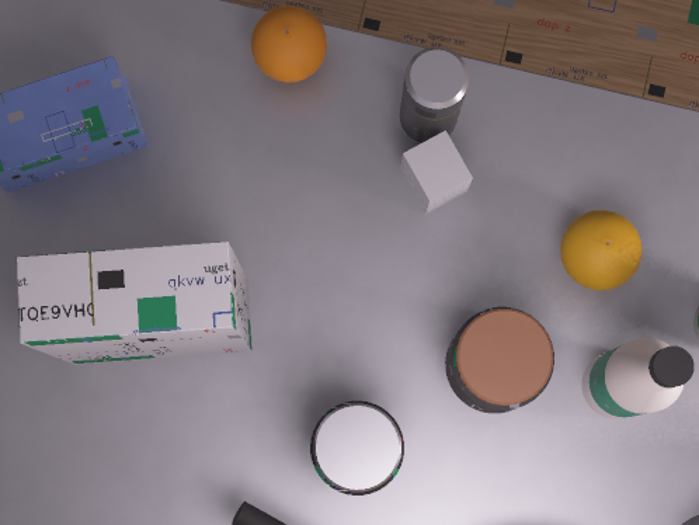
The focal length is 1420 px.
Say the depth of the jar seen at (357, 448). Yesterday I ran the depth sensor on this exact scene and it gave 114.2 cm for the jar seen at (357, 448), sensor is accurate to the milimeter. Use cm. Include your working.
Distance = 114.2 cm, as given
There's nothing to calculate: the depth is 114.2 cm.
